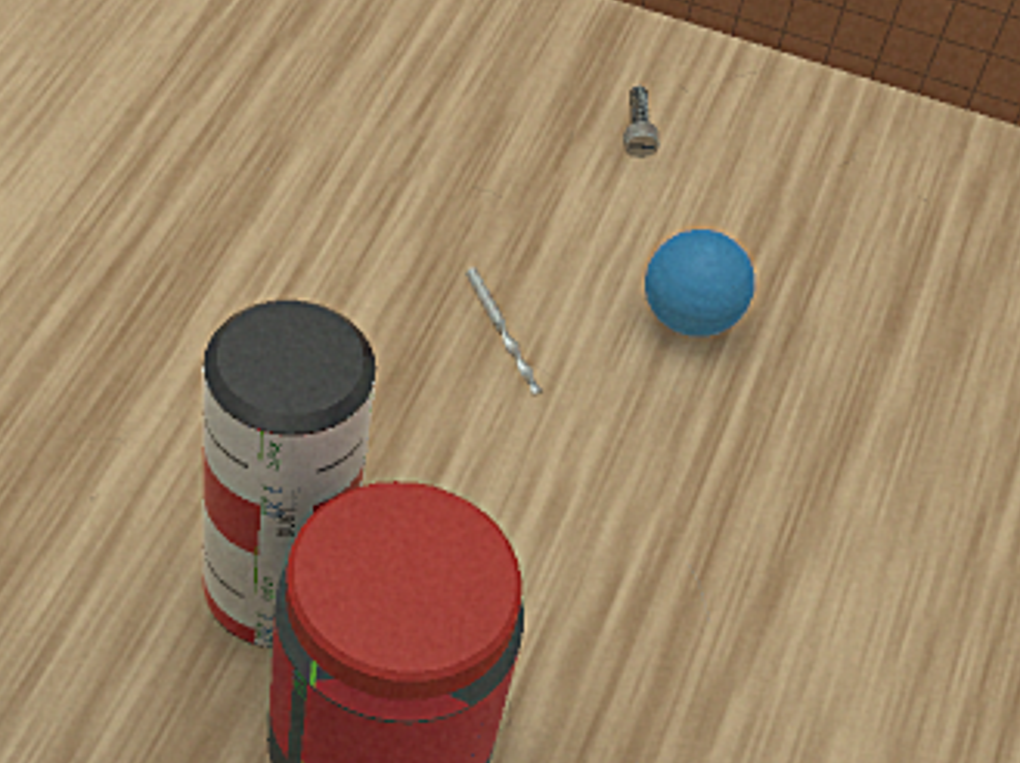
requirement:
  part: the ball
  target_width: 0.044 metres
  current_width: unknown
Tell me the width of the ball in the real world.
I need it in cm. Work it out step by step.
Distance from the camera ≈ 73.0 cm
Endpoints: (646, 283), (751, 283)
Size in pixels = 751 - 646 = 105 px
Focal length ≈ 1870 px
Physical size = distance from the camera * size in pixels / focal length = 73.0 * 105 / 1870 = 4.1 cm
